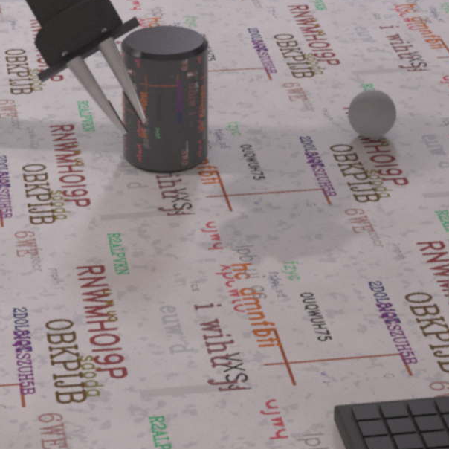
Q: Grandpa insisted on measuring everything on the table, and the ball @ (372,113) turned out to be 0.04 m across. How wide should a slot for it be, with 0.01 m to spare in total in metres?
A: 0.05 m
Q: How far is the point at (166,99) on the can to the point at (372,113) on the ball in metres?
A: 0.19 m
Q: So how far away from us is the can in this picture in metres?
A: 1.5 m
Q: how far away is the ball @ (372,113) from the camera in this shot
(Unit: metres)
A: 1.57 m
